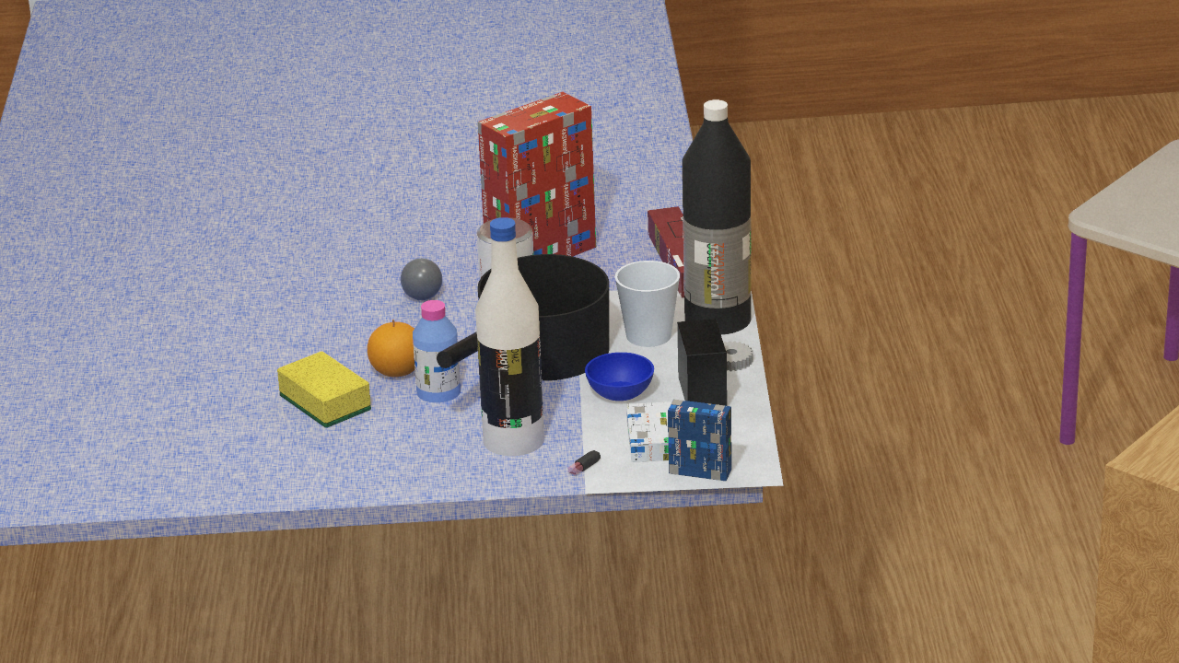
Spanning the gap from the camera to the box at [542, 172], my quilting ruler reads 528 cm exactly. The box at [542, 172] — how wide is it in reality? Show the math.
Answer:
Distance from the camera ≈ 528.0 cm, as given
Edges: (481, 177), (593, 173)
Size in the image = √((593 - 481)² + (177 - 173)²) = 112 px
Focal length ≈ 2860 px
Real size = distance from the camera · size in the image / focal length = 528.0 · 112 / 2860 = 20.7 cm
